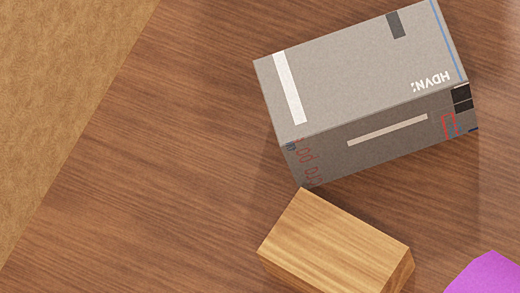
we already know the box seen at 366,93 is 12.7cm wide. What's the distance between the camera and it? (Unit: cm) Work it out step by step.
Real size ≈ 12.7 cm, as given
Edge pixels: (273, 127), (460, 61)
Size in pixels = √((460 − 273)² + (127 − 61)²) = 198 px
Focal length ≈ 1680 px
Distance from the camera = focal length × real size / size in pixels = 1680 × 12.7 / 198 = 107.8 cm
